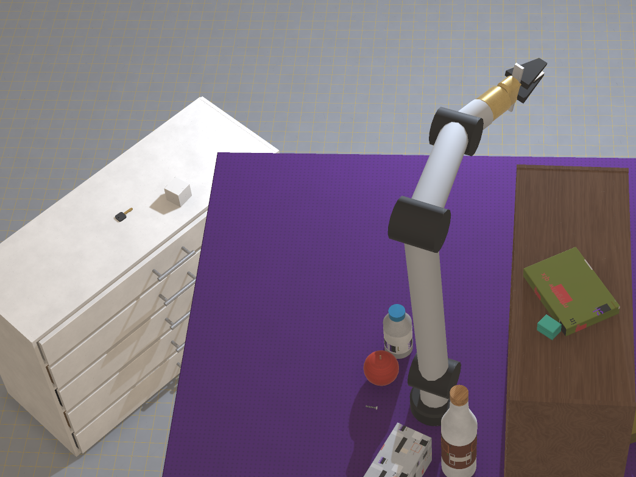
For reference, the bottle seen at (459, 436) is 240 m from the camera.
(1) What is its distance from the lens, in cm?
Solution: Roughly 241 cm. The 240 m figure must have the wrong number or unit.
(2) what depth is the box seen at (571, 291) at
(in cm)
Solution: 216 cm
